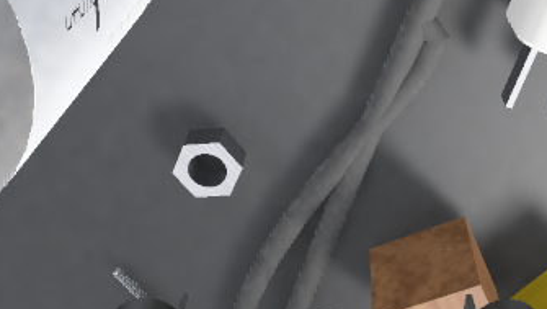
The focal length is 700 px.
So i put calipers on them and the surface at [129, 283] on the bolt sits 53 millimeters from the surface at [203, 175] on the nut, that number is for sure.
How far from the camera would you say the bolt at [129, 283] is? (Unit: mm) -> 245 millimeters.
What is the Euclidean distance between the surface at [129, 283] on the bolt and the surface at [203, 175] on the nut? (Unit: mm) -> 53 millimeters.
